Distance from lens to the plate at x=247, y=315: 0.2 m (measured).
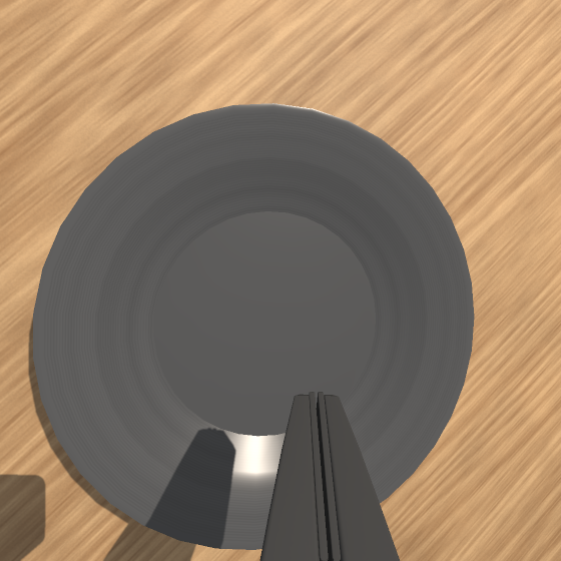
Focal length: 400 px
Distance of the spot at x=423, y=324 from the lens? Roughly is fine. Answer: 0.21 m.
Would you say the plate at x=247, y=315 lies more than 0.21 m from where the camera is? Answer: No.
